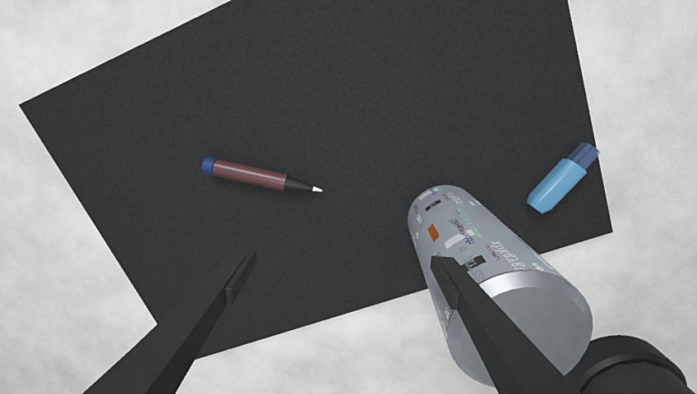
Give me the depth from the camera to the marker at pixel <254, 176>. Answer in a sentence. The camera is separated from the marker at pixel <254, 176> by 0.233 m.
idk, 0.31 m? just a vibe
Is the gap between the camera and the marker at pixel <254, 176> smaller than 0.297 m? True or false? True.
